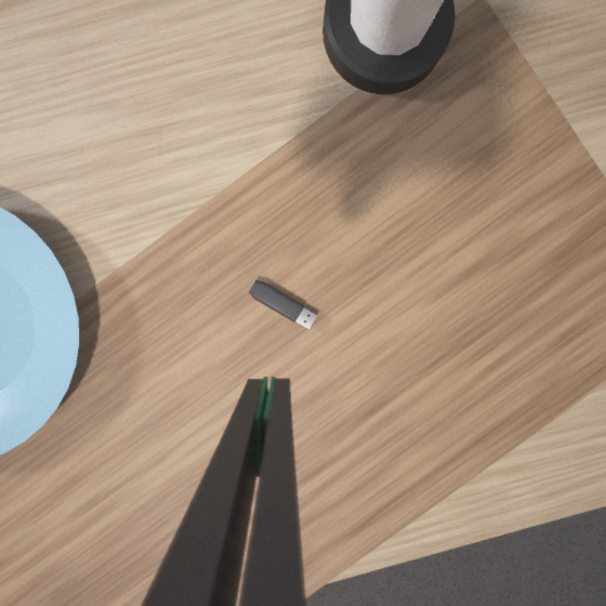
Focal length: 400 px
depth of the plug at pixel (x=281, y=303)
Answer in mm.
292 mm
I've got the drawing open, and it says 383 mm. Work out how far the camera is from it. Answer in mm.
383 mm
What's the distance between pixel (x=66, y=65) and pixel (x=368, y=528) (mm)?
541 mm
